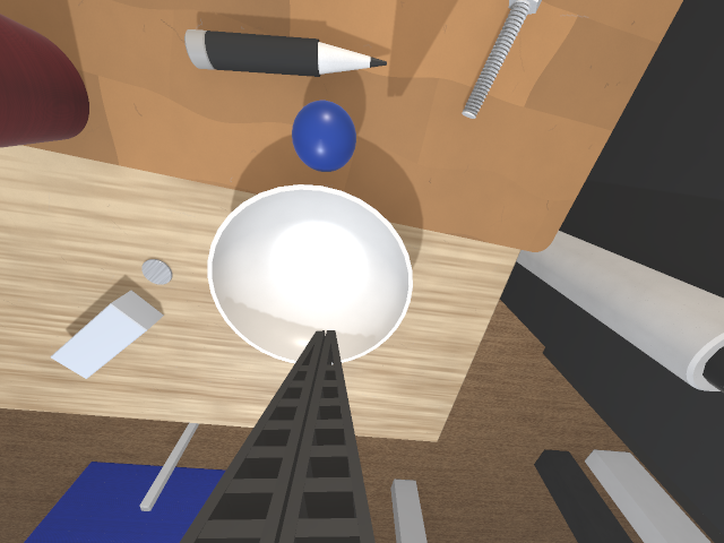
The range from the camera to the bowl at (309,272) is 8.8 in.
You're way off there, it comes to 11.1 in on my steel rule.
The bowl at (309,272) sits 11.1 in from the camera.
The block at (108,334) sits 11.1 in from the camera.
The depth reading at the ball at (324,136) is 7.4 in.
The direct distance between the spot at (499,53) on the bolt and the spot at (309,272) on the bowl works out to 9.6 in.
